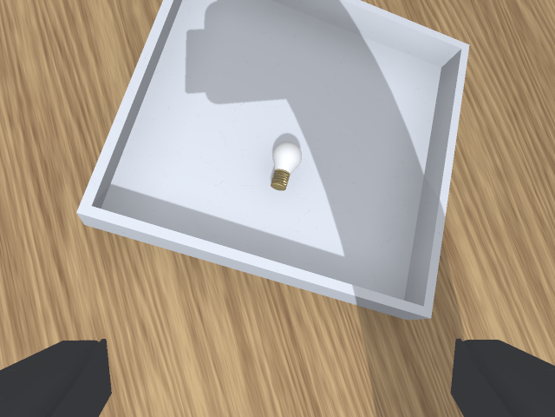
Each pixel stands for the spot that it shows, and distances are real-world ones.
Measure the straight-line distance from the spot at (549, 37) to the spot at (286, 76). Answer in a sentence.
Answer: The vector from the spot at (549, 37) to the spot at (286, 76) has a length of 282 millimetres.
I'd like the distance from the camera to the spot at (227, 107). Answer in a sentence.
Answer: The camera sees the spot at (227, 107) at a depth of 355 millimetres.
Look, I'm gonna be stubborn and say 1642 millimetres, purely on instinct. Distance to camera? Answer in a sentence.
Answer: The distance from the camera to the spot at (227, 107) is 355 millimetres.
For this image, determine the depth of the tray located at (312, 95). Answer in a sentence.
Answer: Seen from the camera, the tray located at (312, 95) lies at a depth of 376 millimetres.
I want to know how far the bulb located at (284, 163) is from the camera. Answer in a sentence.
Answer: The range from the camera to the bulb located at (284, 163) is 334 millimetres.
